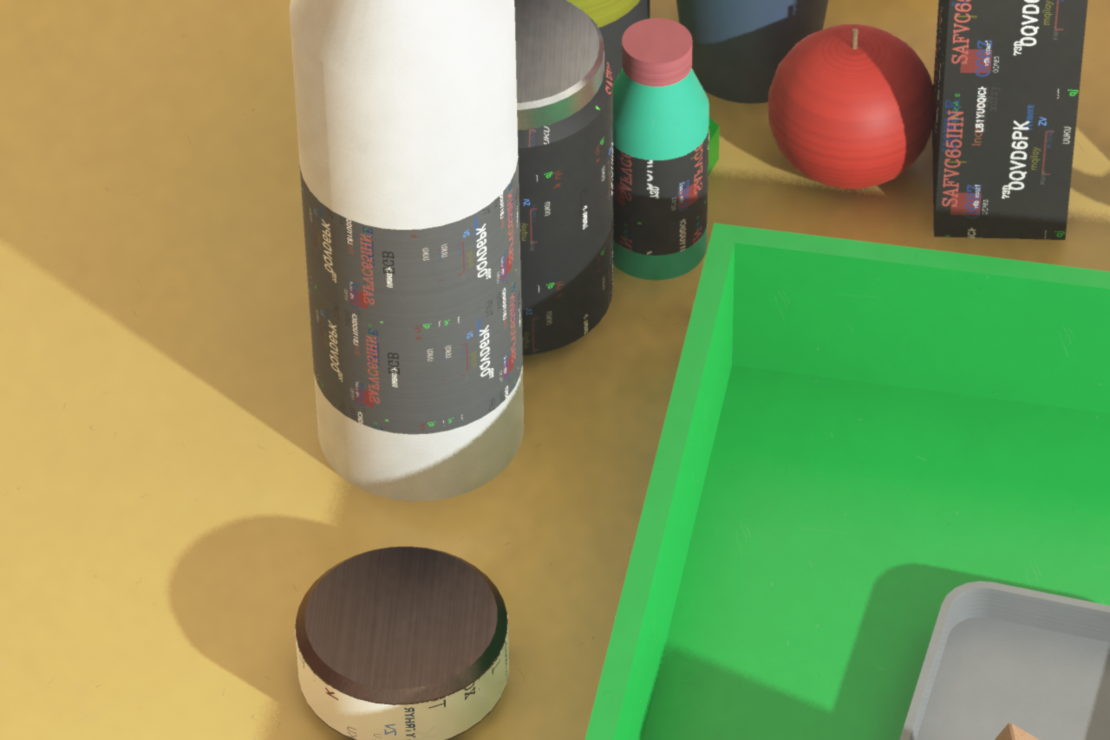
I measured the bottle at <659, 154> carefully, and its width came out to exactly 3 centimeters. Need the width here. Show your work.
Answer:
Actual size ≈ 3.0 cm (from the question)
There's nothing to calculate: the width is 3.0 cm.
